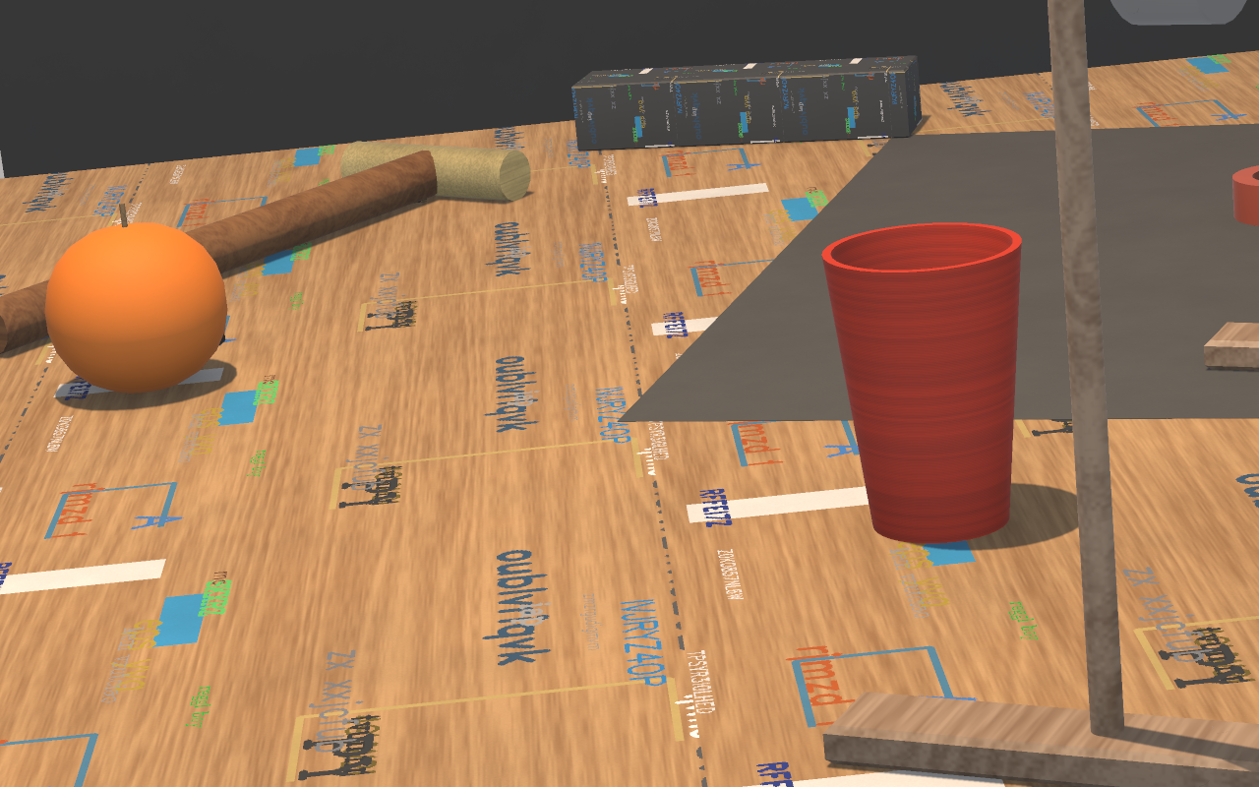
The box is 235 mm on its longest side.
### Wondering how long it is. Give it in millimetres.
235 mm

